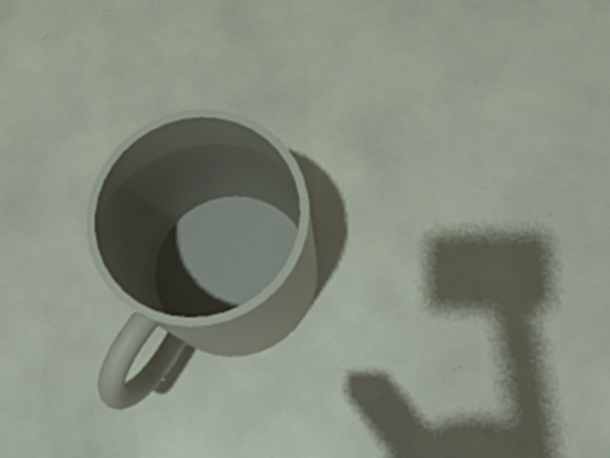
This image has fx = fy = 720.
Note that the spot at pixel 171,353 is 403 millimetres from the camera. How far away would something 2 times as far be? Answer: 806 millimetres.
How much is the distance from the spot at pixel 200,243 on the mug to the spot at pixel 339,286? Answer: 91 millimetres.
